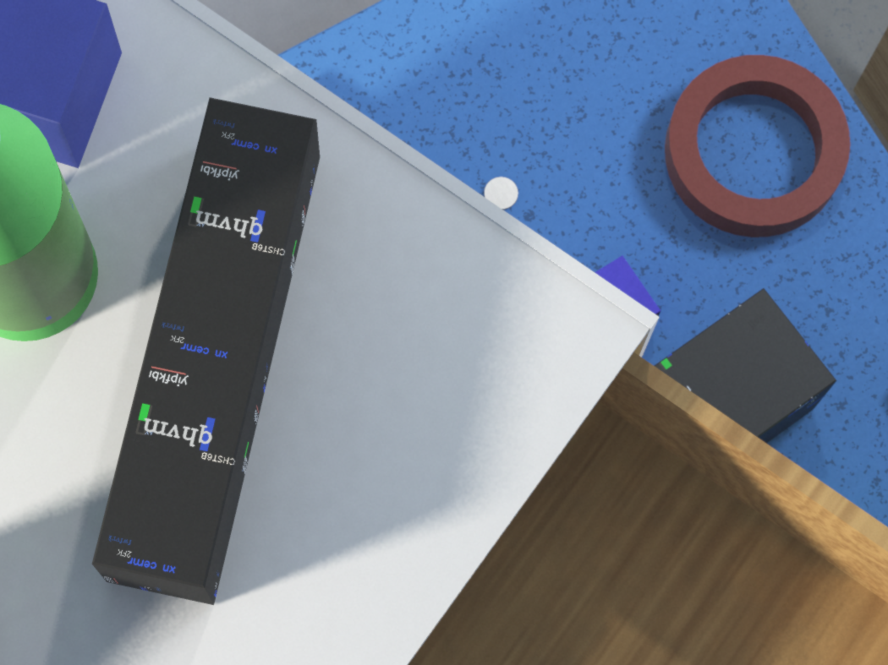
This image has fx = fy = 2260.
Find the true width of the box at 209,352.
0.048 m

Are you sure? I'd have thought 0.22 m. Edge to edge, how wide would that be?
0.048 m

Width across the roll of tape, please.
0.108 m

